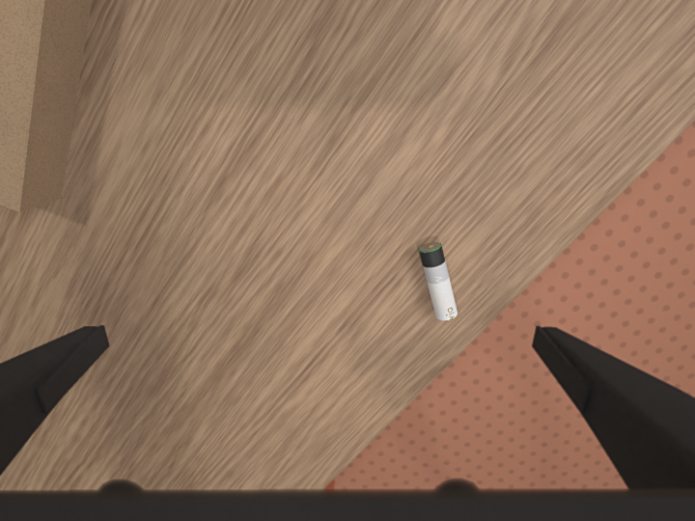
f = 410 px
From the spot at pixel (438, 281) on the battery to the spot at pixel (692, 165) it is 113.2 cm.
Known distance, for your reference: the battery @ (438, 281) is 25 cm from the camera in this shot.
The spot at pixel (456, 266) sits 26.2 cm from the camera.
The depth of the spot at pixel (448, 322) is 27.7 cm.
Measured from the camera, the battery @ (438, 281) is 25 cm away.
